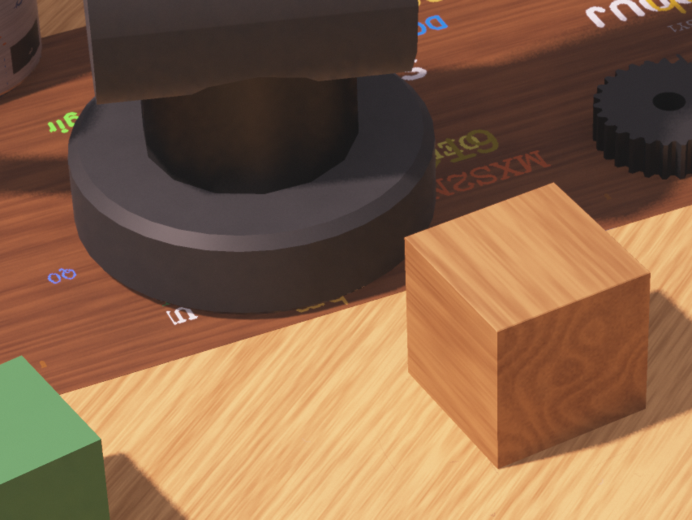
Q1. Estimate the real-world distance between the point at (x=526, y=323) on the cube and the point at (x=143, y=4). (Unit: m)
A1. Approximately 0.167 m.

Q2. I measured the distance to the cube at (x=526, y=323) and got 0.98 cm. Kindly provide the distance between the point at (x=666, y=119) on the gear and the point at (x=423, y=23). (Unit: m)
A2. Just about 0.13 m.

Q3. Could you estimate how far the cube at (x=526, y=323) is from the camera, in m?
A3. Roughly 0.982 m. The 0.98 cm figure must have the wrong number or unit.

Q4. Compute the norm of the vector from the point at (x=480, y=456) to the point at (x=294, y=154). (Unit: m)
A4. Straight line: 0.132 m.

